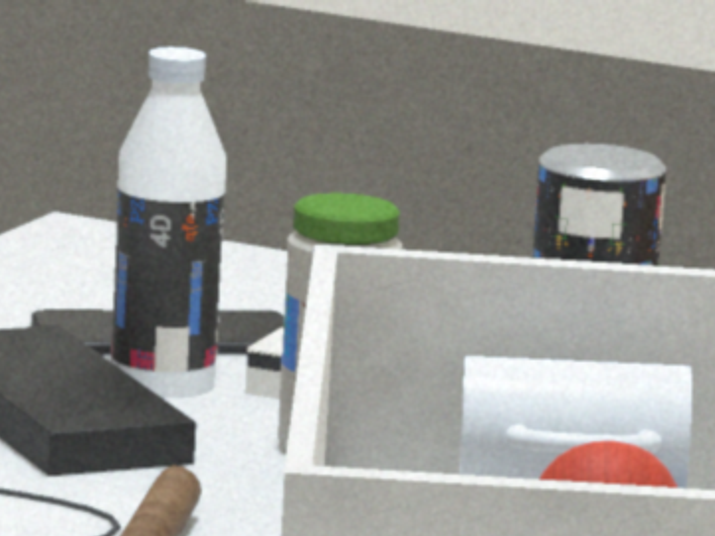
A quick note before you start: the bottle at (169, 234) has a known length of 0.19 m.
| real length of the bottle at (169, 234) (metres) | 0.19 |
